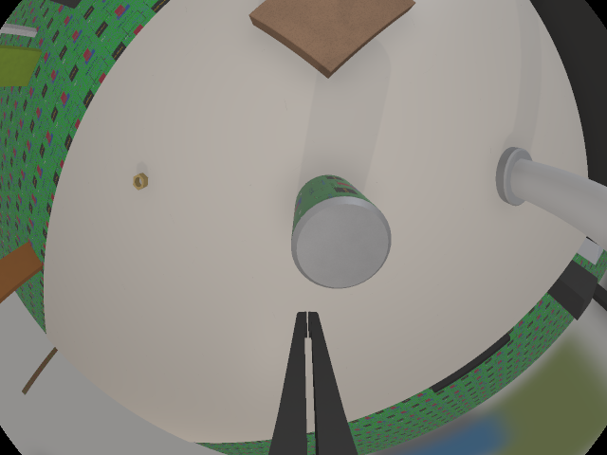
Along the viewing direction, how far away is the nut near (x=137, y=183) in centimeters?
23.8 centimeters.
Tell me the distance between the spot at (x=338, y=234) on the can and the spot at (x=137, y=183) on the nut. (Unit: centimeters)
26.5 centimeters.
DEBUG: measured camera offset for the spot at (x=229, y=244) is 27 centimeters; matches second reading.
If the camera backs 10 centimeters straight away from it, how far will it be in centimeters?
37 centimeters.
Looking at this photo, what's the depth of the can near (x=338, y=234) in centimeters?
14.8 centimeters.
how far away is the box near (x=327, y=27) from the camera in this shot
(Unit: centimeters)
15.9 centimeters.
